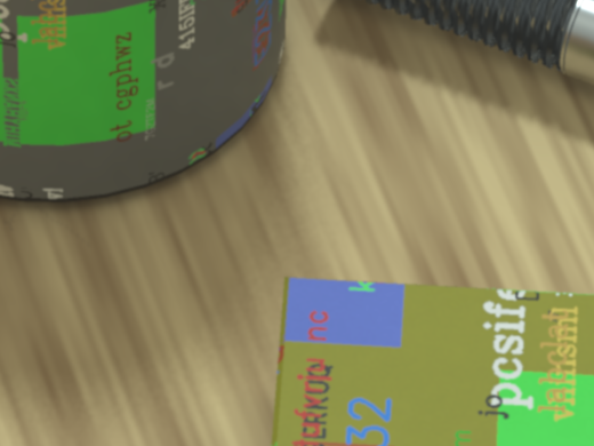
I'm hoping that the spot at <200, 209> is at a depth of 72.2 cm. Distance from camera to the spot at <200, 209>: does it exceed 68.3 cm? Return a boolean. True
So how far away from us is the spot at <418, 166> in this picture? About 88.8 cm
